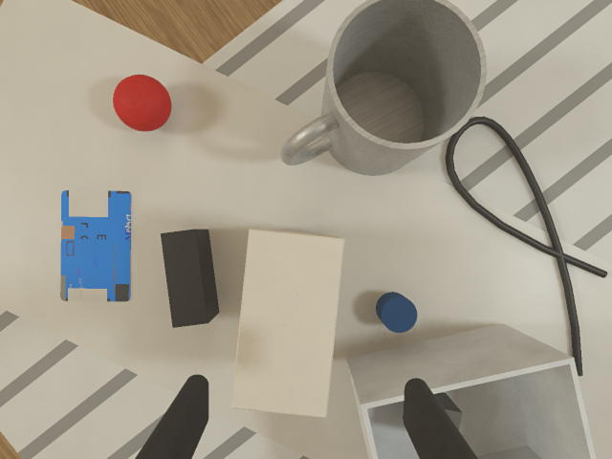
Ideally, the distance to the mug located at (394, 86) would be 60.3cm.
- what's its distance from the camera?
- 31.4cm
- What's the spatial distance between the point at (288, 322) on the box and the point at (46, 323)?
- 21.9cm
